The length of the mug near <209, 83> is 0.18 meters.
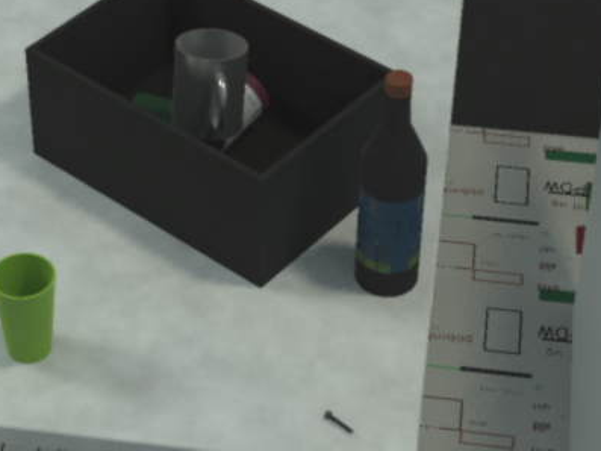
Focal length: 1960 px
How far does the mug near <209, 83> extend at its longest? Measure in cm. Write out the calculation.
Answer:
Actual size = 18.0 cm (from the question)
Answer: 18.0 cm
